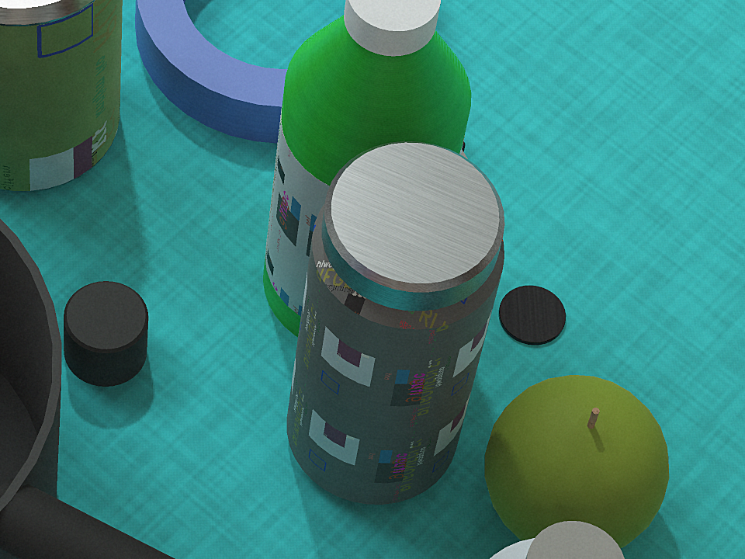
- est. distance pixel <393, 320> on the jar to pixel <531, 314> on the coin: 6.4 inches
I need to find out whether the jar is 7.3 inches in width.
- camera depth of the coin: 37.8 inches
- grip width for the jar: 2.4 inches
